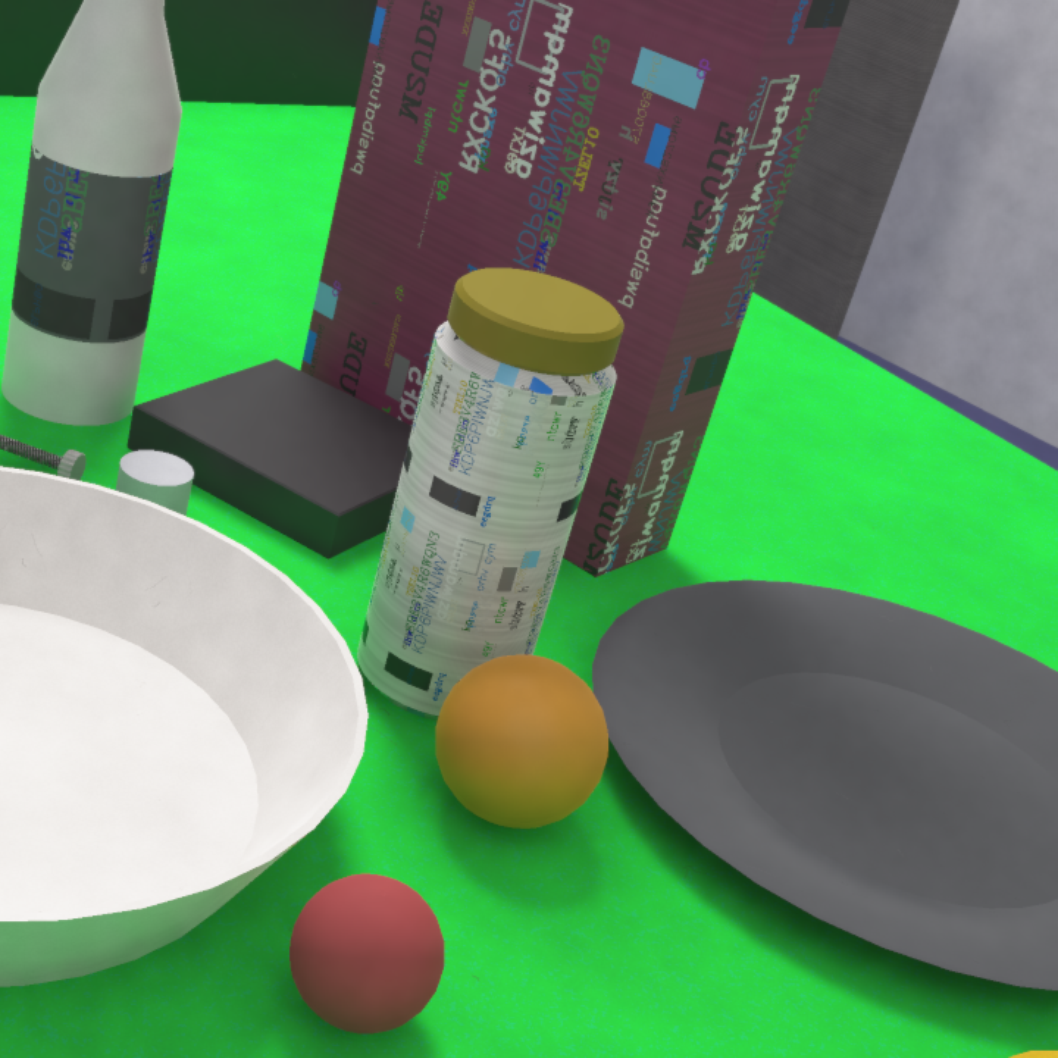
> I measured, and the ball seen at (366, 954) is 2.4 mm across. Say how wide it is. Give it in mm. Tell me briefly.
About 41 mm, going by the photo. Is 2.4 mm a typo?
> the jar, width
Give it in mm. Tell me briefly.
It's about 60 mm across.
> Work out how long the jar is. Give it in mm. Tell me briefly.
My estimate is 159 mm.
